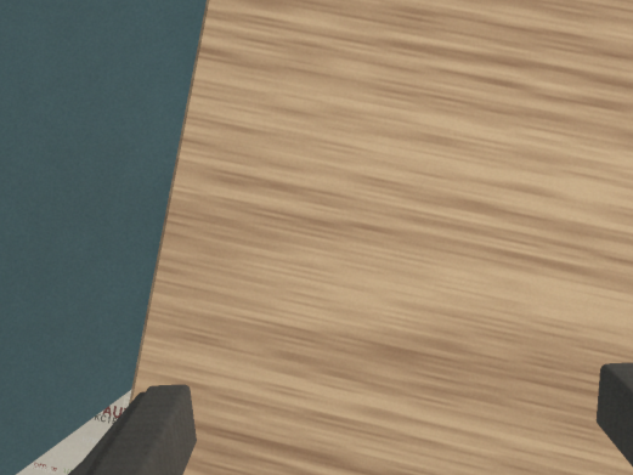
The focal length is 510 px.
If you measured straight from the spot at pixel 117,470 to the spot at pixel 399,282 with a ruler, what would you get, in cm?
Around 13.8 cm
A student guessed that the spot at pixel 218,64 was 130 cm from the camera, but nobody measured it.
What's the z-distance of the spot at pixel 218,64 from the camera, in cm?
Around 20.6 cm
